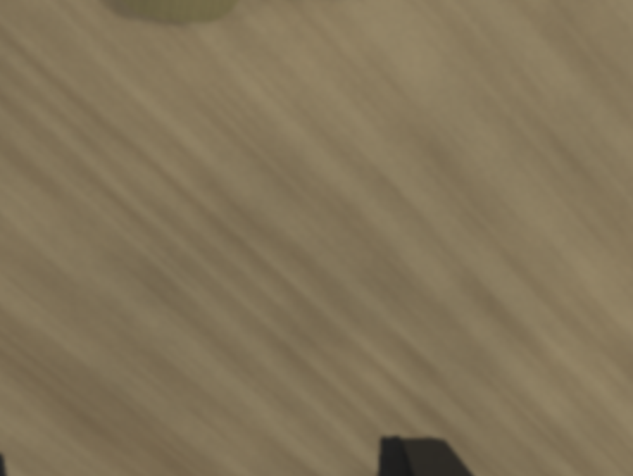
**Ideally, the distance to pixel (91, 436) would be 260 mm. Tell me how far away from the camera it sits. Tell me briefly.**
Estimated at 246 mm.

